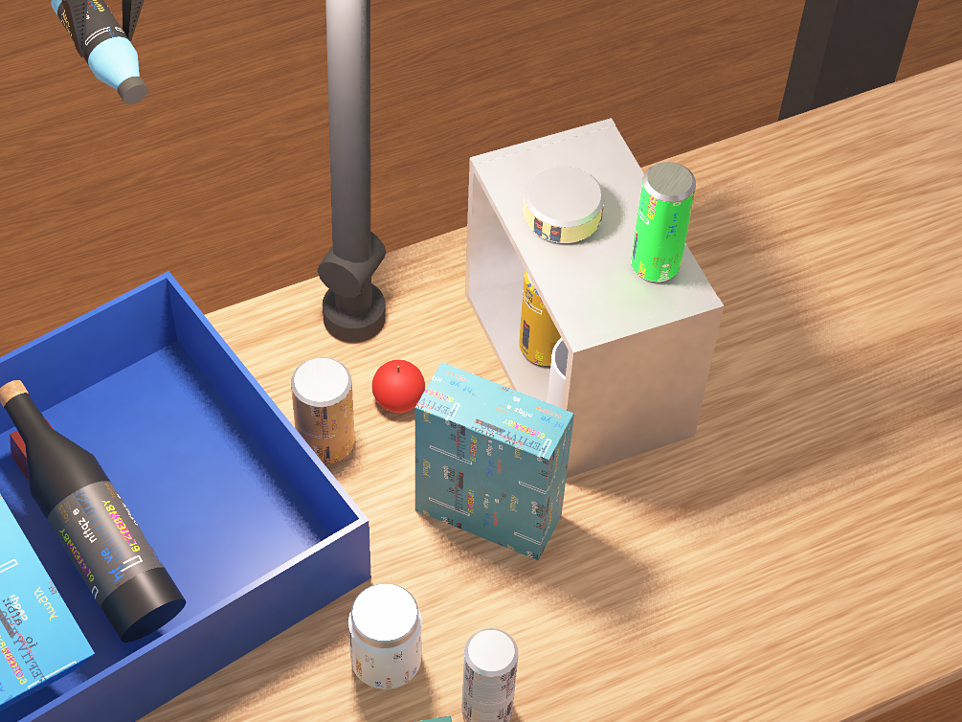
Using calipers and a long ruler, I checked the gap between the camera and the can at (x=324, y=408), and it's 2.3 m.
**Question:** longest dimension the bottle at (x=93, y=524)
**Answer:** 0.4 m

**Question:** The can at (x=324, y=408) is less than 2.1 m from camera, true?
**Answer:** No

